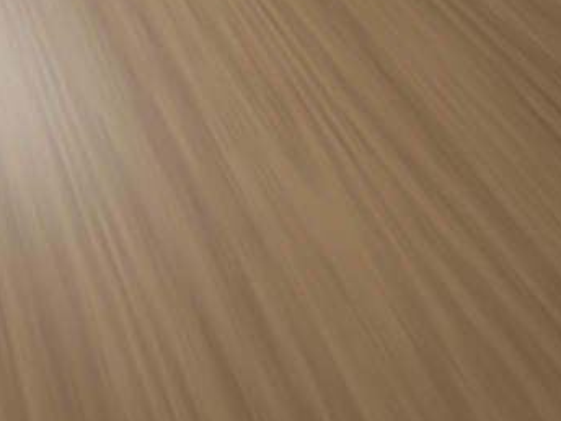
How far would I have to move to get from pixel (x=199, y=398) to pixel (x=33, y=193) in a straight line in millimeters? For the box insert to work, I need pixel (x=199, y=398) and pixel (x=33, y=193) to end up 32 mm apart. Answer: 79 mm
